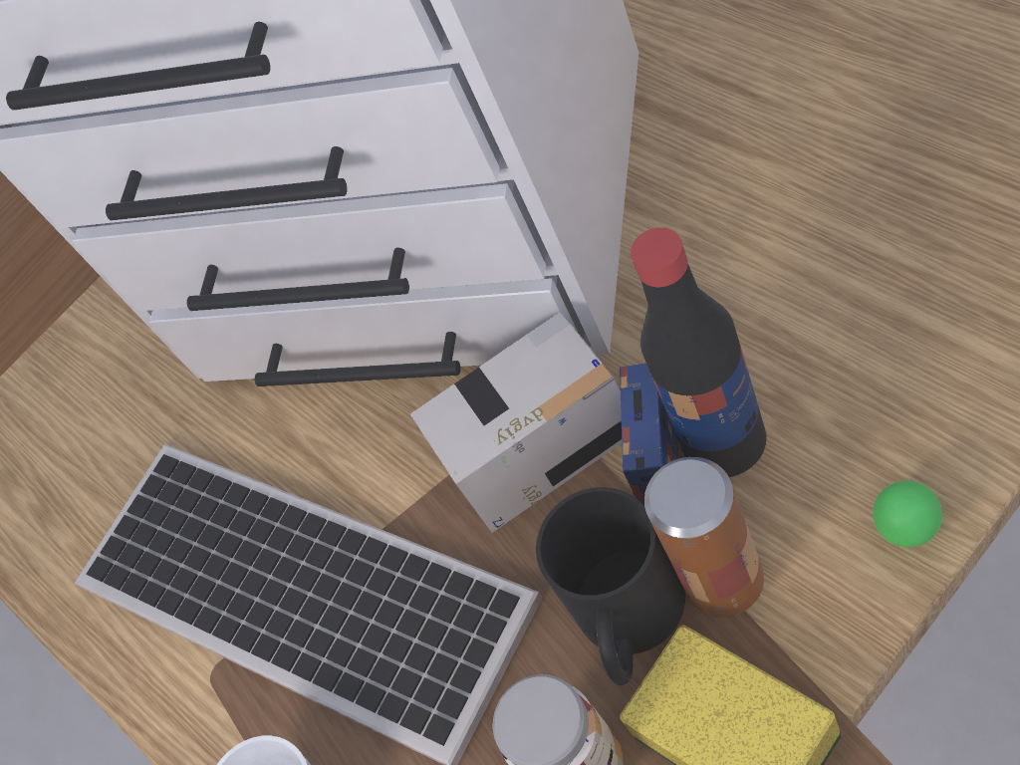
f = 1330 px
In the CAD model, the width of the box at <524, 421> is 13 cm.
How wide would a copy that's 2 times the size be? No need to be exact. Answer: 26 cm
